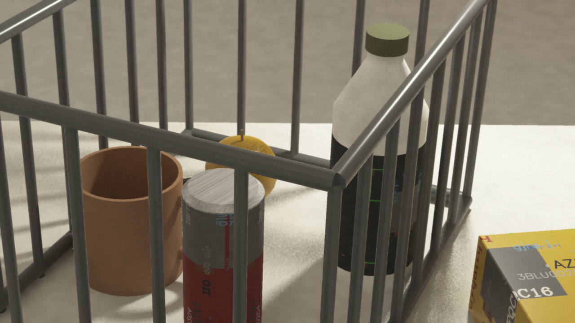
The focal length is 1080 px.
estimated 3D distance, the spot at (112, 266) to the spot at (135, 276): 1.9 cm
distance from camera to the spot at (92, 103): 249.7 cm
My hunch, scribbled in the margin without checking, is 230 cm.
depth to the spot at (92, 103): 249.7 cm
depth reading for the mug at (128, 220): 76.8 cm
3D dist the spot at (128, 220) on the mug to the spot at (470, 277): 26.9 cm
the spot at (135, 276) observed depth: 79.3 cm
